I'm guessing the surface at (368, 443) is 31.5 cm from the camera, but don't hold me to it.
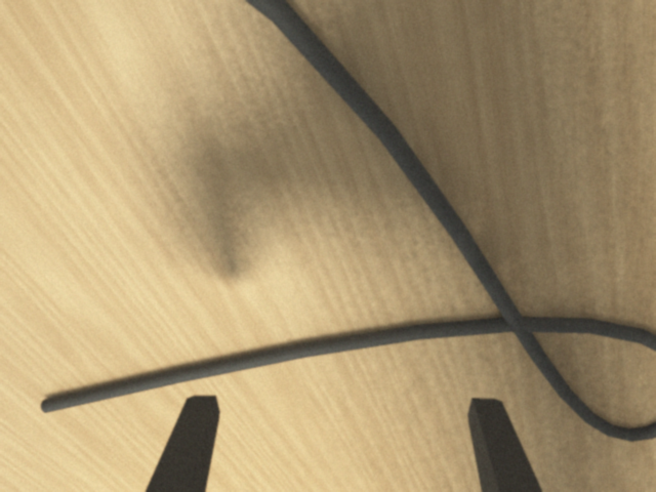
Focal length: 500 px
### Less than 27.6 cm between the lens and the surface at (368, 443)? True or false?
True

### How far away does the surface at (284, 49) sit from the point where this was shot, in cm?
10.6 cm

